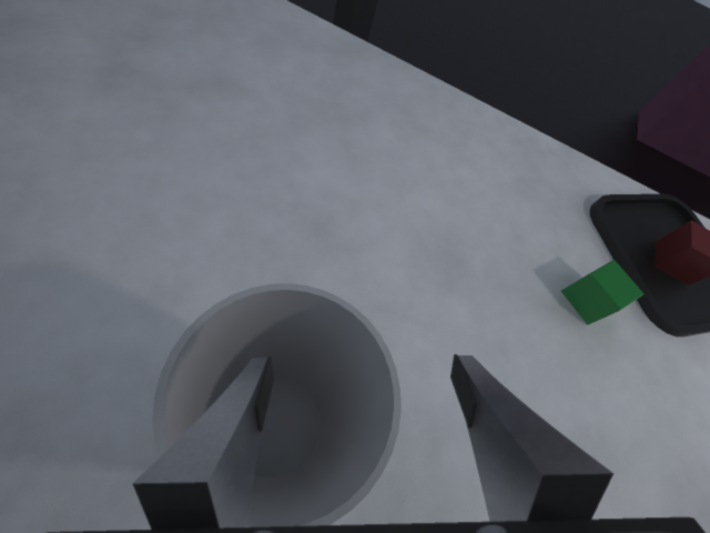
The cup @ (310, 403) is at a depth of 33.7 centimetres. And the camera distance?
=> According to the information above, 33.7 centimetres.
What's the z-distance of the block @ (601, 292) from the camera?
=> That's 42.6 centimetres.
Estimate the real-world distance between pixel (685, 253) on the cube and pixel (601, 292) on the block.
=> It comes to 17.7 centimetres.
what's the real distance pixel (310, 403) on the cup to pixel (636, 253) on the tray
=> Straight line: 50.6 centimetres.
